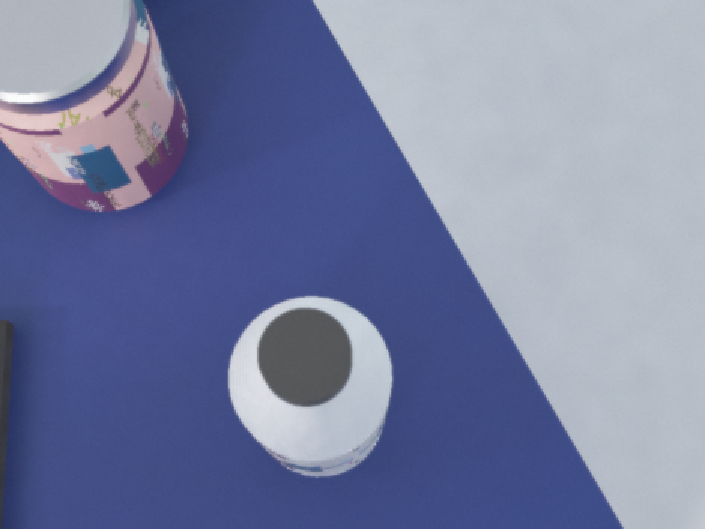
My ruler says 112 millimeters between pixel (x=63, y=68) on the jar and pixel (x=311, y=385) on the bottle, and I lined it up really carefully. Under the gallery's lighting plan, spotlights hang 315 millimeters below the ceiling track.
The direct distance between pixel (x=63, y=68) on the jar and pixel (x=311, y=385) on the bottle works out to 112 millimeters.
